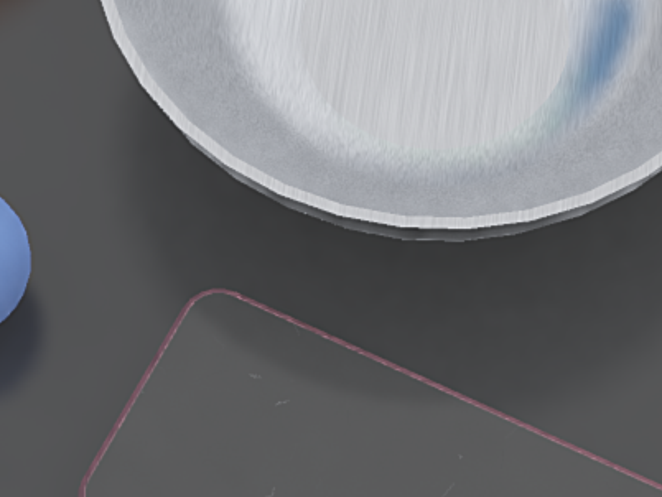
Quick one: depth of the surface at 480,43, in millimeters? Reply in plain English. About 813 mm from the camera.
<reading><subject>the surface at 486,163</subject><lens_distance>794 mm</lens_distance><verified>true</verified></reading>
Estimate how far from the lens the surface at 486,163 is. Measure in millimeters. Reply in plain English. Based on your figure, 794 mm.
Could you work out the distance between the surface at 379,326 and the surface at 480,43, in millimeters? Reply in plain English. 86 mm
